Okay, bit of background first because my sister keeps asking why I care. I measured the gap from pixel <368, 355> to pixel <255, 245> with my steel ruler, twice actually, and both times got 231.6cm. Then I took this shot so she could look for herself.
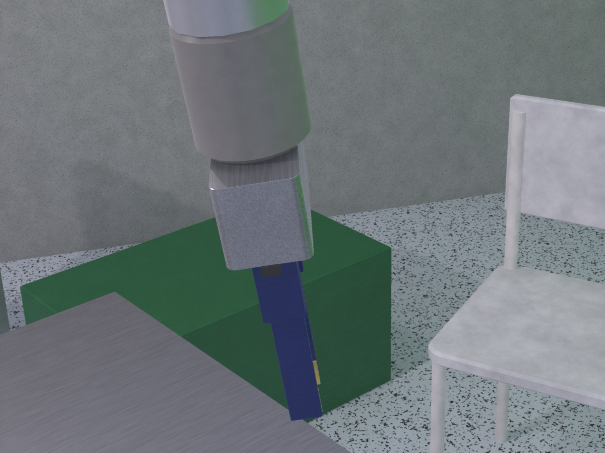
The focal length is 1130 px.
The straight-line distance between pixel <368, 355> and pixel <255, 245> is 231.6cm.
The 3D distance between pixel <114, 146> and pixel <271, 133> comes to 306.3cm.
